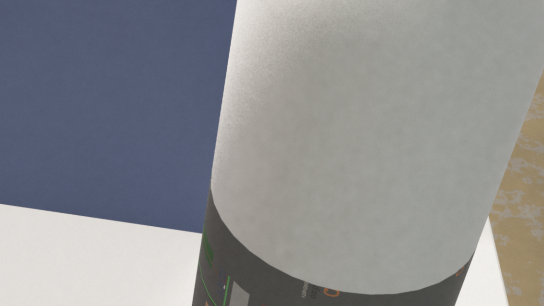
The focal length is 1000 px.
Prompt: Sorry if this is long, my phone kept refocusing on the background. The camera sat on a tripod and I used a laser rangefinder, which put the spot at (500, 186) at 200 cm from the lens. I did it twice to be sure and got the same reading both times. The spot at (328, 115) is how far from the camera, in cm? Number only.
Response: 25.3

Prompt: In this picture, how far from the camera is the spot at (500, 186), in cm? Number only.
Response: 200

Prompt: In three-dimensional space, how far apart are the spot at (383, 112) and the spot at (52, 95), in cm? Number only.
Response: 26.4

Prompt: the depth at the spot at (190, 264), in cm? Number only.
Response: 50.6

